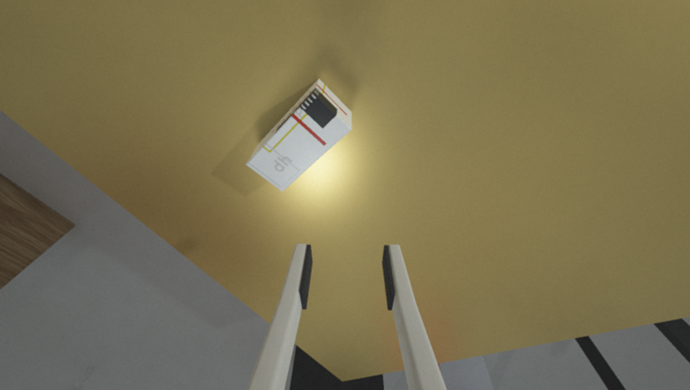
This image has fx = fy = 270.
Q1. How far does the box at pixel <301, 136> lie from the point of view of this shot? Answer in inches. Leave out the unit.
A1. 8

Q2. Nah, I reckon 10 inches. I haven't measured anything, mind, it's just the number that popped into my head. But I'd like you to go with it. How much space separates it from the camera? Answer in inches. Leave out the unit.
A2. 8

